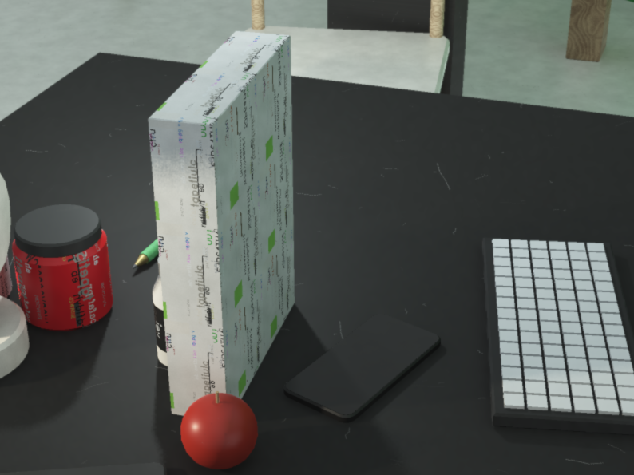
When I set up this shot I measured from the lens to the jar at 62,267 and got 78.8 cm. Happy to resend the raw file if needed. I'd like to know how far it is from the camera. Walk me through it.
Depth = 78.8 cm, as given
No estimate is needed, so the answer is 78.8 cm.
